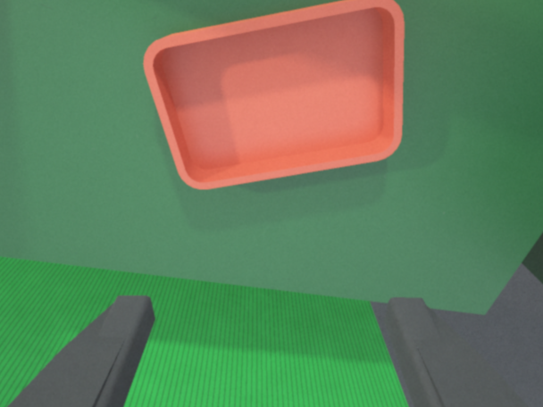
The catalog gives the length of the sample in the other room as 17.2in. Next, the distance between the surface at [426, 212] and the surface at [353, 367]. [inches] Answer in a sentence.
The vector from the surface at [426, 212] to the surface at [353, 367] has a length of 17in.
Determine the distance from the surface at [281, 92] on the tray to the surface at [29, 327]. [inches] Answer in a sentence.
The surface at [281, 92] on the tray and the surface at [29, 327] are 25in apart.
